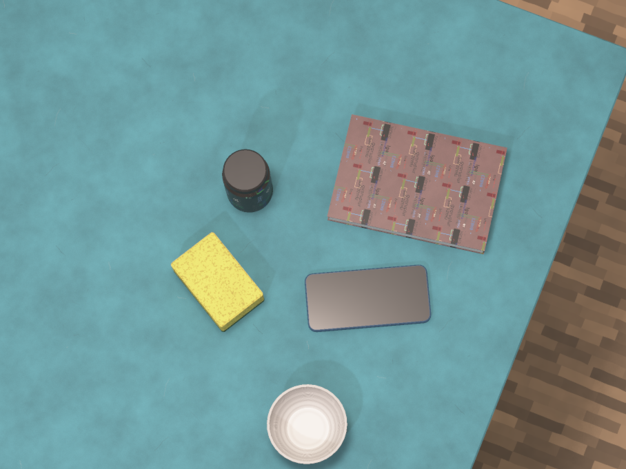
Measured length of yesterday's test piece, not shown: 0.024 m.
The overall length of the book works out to 0.2 m.
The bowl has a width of 0.1 m.
